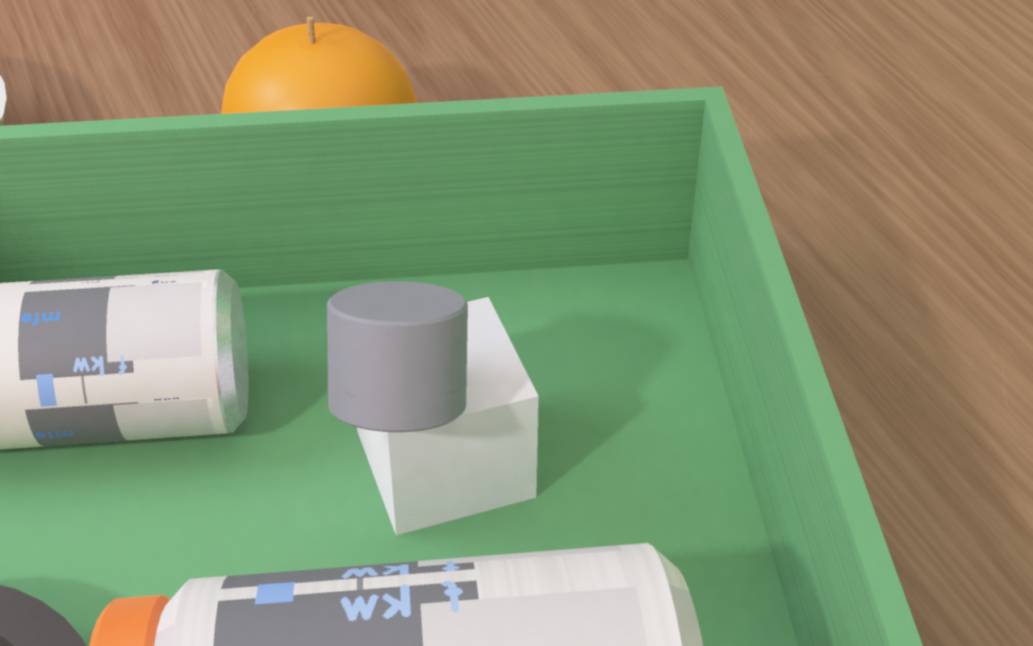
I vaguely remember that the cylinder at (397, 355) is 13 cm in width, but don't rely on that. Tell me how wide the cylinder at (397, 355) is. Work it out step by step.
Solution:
Depth ≈ 40.8 cm
Edge pixels: (328, 356), (466, 356)
Span in pixels = 466 - 328 = 138 px
Focal length ≈ 1470 px
Actual span = depth · span in pixels / focal length = 40.8 · 138 / 1470 = 3.8 cm
